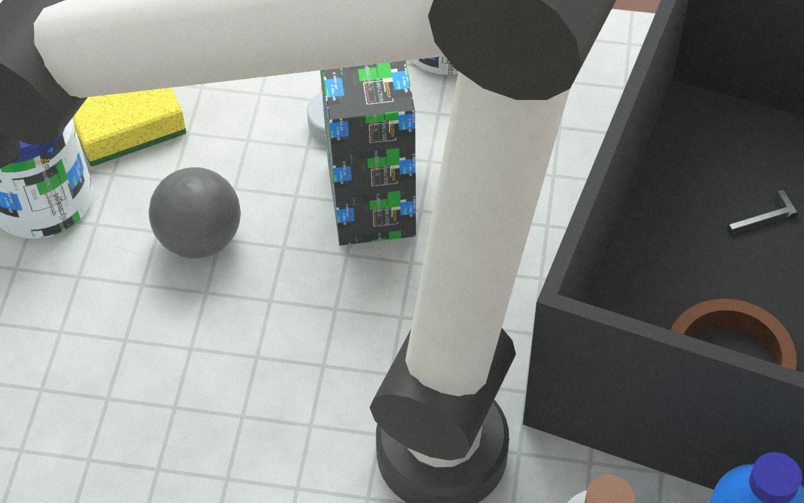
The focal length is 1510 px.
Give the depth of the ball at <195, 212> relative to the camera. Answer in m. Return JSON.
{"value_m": 1.175}

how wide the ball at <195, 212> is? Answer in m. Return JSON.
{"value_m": 0.071}

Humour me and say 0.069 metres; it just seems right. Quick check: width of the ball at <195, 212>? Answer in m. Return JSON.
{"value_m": 0.071}

